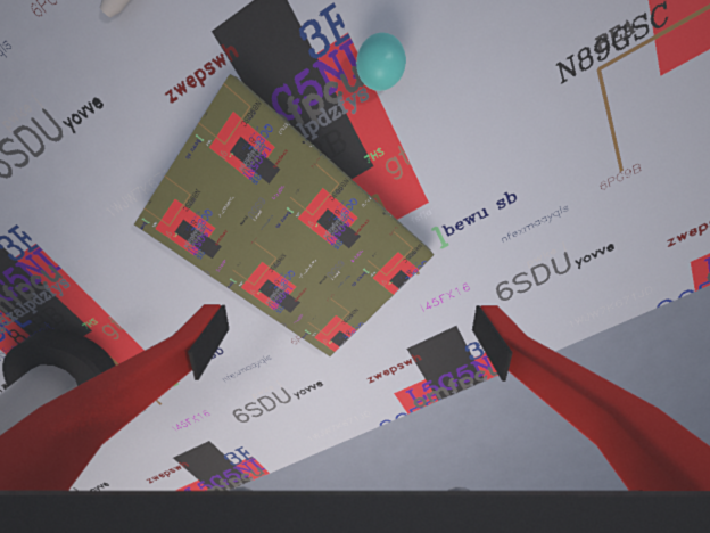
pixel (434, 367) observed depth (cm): 32.9
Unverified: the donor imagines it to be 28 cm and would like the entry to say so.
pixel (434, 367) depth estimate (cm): 32.9
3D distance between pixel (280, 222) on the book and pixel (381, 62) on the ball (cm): 12.8
